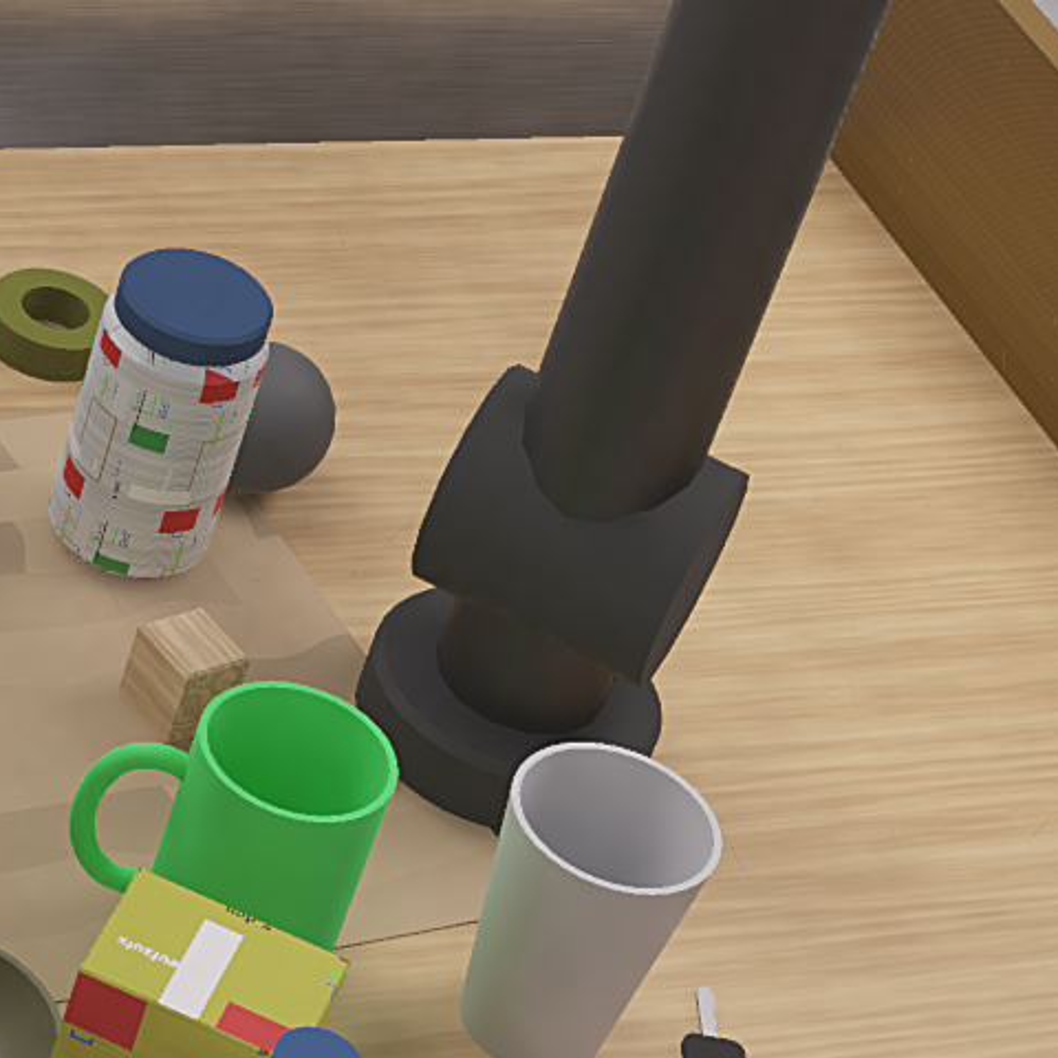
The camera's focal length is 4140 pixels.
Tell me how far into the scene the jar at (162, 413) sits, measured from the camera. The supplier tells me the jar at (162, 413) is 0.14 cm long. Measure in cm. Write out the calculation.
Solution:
0.14 cm can't be right, so I'll go by the picture.
True size ≈ 14.0 cm
Edge pixels: (114, 571), (209, 255)
Apparent size = √((209 − 114)² + (571 − 255)²) = 330 px
Distance from the camera = focal length × true size / apparent size = 4140 × 14.0 / 330 = 175.6 cm
